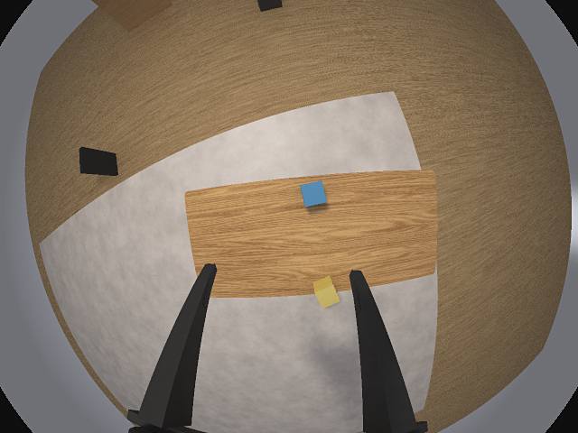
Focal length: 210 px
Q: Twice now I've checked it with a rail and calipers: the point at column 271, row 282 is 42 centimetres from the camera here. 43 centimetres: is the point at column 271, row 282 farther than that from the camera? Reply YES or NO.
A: NO.
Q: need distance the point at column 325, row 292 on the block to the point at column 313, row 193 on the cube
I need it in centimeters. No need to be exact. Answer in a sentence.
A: The segment joining the point at column 325, row 292 on the block and the point at column 313, row 193 on the cube has a length of 18 centimetres.
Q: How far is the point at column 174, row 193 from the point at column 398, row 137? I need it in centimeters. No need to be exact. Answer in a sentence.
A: The vector from the point at column 174, row 193 to the point at column 398, row 137 has a length of 50 centimetres.
